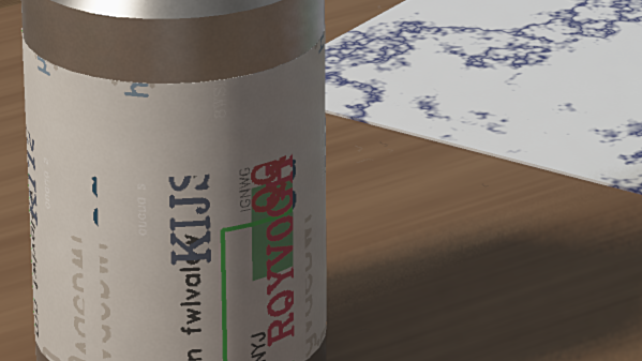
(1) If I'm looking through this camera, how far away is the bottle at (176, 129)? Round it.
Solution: 77cm.
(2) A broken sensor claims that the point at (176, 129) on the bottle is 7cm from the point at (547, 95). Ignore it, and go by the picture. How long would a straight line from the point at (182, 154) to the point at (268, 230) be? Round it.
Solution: 3cm.
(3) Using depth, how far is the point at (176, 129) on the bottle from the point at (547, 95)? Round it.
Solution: 25cm.
